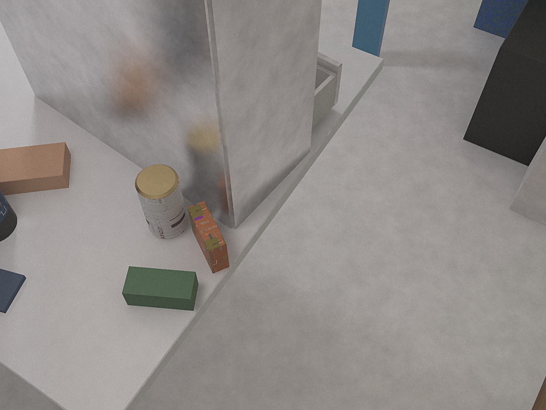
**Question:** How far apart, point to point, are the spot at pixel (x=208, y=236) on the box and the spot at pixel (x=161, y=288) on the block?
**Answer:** 10.4 centimeters

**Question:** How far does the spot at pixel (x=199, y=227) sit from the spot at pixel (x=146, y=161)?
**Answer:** 19.5 centimeters

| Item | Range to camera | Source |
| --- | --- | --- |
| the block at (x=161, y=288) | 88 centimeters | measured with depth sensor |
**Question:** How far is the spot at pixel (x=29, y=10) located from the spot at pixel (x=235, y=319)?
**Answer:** 108.8 centimeters

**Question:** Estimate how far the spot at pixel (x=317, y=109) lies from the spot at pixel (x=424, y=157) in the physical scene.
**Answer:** 111.7 centimeters

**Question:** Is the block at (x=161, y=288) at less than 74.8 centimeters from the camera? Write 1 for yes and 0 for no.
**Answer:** 0

